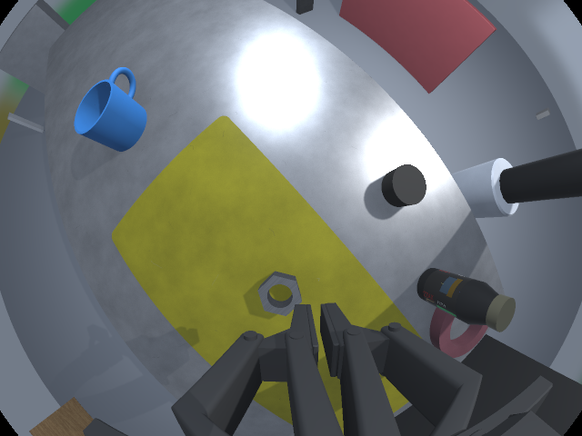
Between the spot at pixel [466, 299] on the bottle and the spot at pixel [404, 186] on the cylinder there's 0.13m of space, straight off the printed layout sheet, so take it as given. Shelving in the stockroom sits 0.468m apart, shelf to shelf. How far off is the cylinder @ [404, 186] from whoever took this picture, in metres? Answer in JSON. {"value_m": 0.204}
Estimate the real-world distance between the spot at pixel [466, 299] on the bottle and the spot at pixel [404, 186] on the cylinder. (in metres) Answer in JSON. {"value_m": 0.13}
